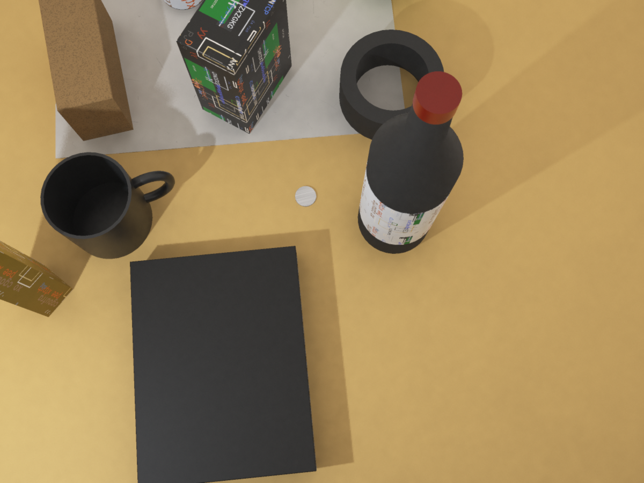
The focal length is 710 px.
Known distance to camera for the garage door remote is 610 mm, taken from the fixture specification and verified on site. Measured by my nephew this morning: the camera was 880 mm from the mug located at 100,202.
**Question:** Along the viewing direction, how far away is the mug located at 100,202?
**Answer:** 880 mm

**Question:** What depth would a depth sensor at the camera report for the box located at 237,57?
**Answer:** 742 mm

